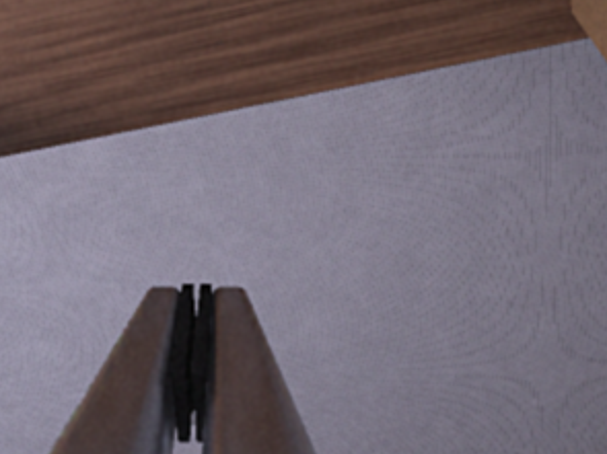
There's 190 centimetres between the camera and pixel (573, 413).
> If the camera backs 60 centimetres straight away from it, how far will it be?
Going by the figure you gave, it's 250 centimetres.
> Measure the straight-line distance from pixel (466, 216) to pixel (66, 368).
88.9 centimetres
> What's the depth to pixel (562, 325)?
172.7 centimetres from the camera.
